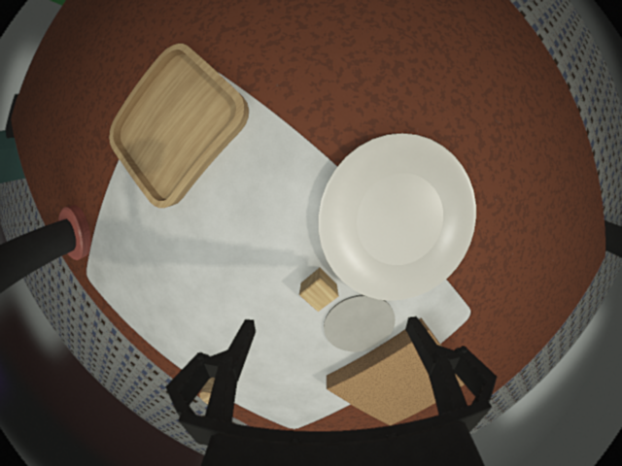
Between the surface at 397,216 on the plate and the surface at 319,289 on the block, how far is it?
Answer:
about 10.4 cm
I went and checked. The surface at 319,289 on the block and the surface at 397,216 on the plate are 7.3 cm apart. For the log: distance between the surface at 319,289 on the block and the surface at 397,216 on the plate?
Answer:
7.3 cm
